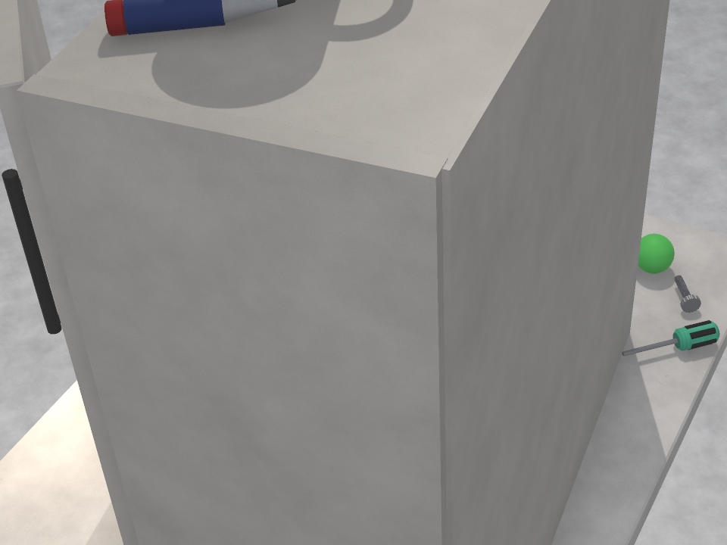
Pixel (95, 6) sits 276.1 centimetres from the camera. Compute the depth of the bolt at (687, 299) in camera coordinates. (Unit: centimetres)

99.5 centimetres

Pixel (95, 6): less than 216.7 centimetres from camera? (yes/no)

No

